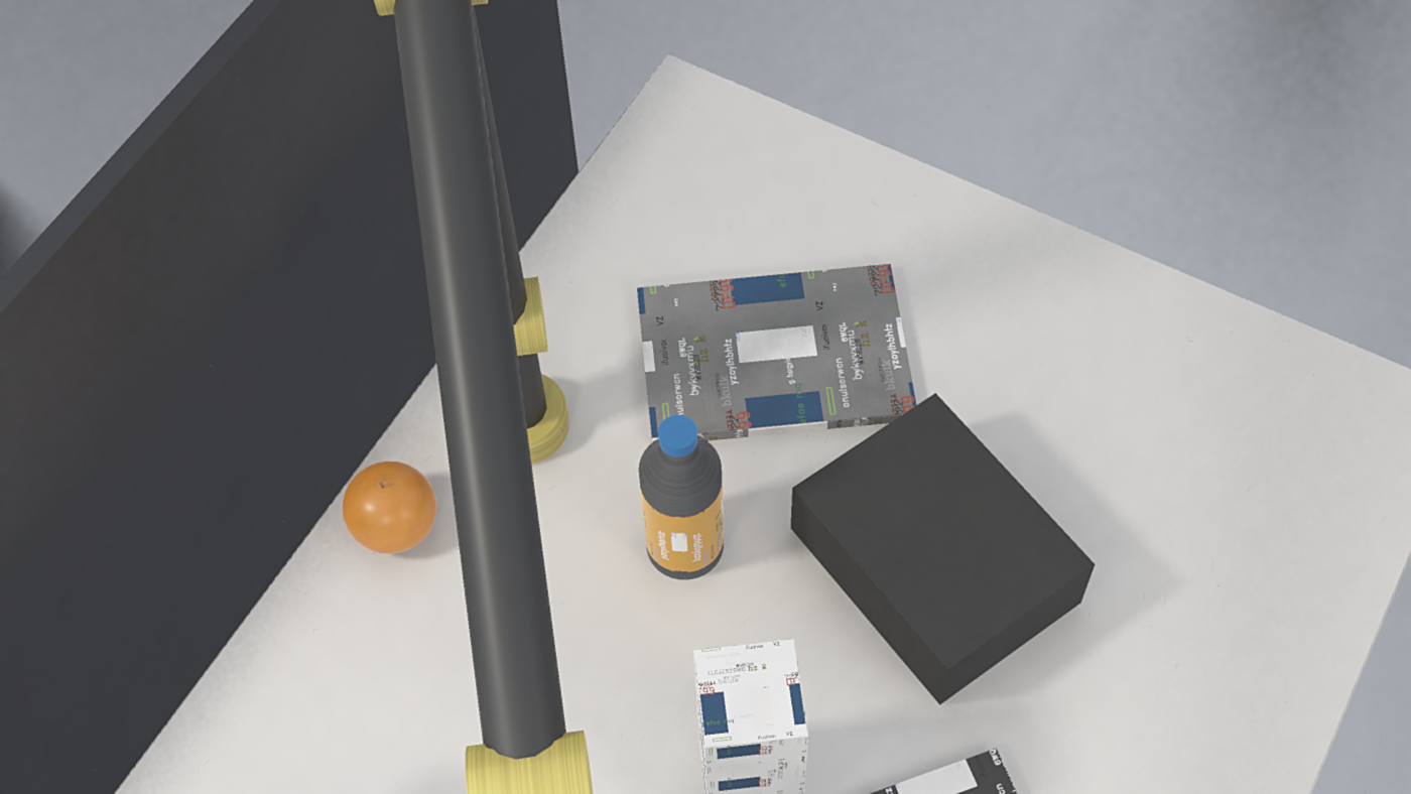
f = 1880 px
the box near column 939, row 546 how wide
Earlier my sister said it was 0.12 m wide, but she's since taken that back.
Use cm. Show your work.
Distance from the camera ~ 154.0 cm
Edge pixels: (857, 445), (1024, 643)
Size in pixels = sqrt((1024 - 857)**2 + (643 - 445)**2) = 259 px
Actual size = distance from the camera * size in pixels / focal length = 154.0 * 259 / 1880 = 21.2 cm
